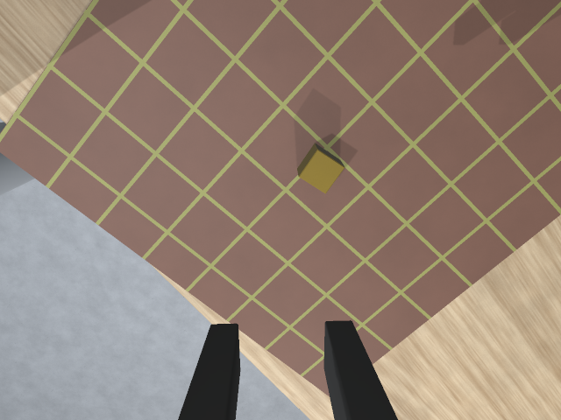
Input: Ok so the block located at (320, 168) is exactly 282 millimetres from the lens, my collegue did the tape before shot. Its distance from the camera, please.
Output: 282 millimetres
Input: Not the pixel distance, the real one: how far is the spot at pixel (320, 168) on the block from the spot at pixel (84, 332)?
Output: 1455 millimetres
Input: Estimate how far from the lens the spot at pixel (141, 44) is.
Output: 274 millimetres
